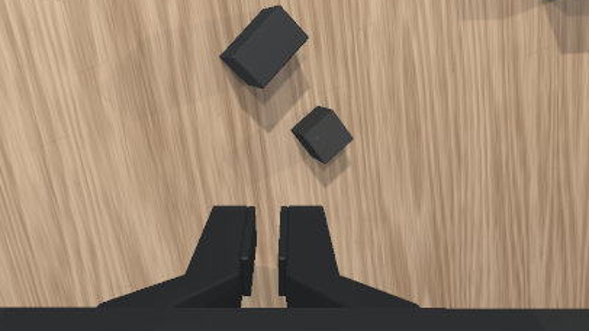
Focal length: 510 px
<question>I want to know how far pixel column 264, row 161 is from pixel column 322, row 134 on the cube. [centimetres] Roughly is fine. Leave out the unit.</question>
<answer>5</answer>
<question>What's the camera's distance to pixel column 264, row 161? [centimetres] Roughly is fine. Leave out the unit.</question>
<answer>40</answer>
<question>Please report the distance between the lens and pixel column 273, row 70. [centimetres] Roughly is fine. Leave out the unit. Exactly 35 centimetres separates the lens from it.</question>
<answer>35</answer>
